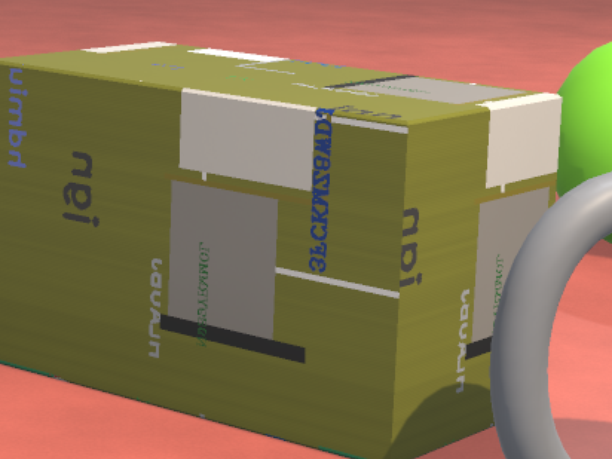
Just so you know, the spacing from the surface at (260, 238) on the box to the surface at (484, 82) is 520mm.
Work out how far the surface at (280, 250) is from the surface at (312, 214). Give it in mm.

10mm.

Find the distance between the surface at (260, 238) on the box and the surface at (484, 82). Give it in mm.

520mm.

